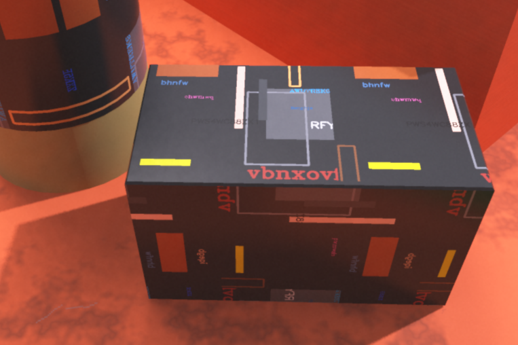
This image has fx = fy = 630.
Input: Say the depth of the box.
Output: 20.9 centimeters.
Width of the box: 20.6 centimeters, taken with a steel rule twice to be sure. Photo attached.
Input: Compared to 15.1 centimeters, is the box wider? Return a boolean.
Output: True
